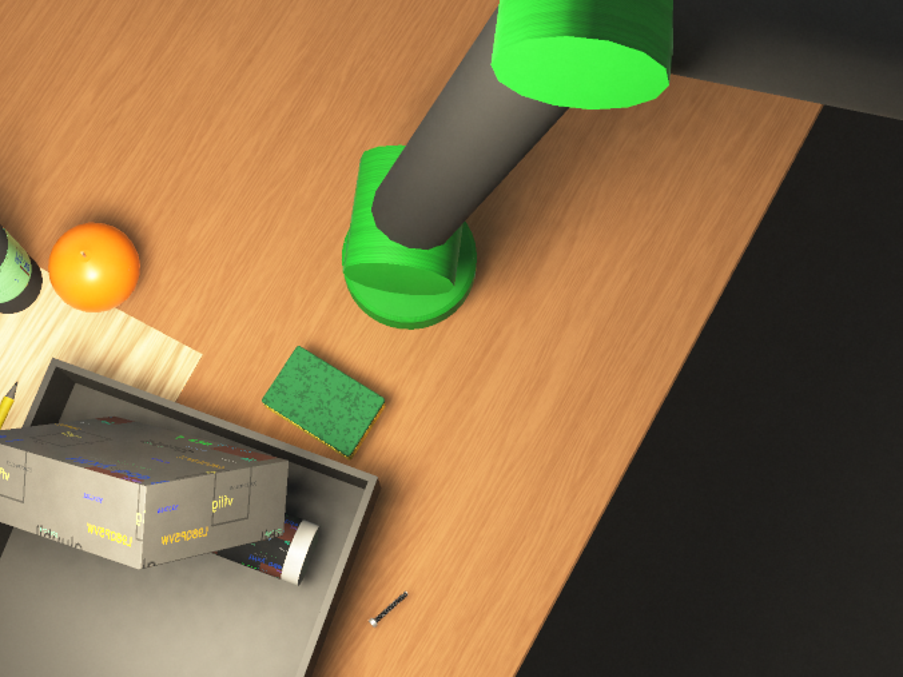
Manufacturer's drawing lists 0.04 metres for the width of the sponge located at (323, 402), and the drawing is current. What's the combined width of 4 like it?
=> 0.16 metres
